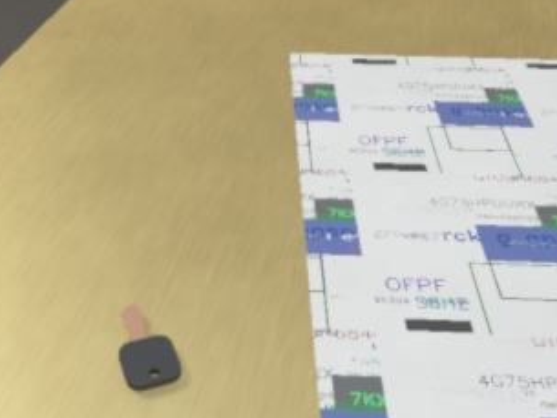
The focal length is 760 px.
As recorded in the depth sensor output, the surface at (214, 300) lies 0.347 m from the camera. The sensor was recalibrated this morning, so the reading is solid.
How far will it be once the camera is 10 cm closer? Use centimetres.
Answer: 24.7
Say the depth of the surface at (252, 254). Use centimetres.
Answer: 37.2
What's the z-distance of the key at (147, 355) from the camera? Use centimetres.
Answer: 31.5
